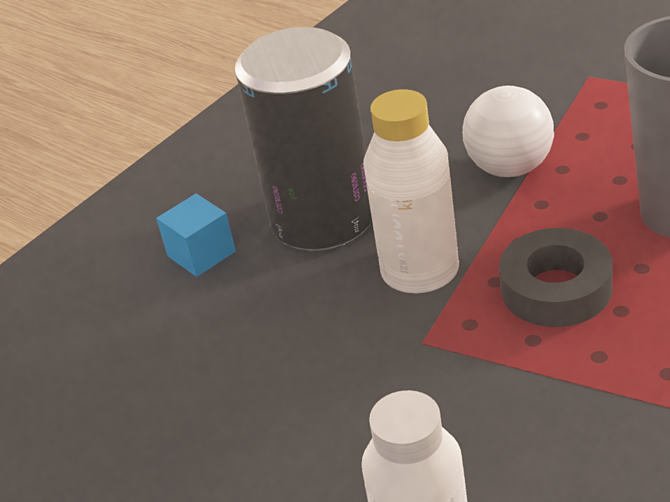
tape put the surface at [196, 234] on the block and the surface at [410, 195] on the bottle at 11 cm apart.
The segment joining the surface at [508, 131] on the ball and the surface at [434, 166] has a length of 7.5 cm.
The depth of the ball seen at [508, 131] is 58.4 cm.
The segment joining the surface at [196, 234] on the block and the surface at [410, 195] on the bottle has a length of 11 cm.
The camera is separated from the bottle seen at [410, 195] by 52.5 cm.
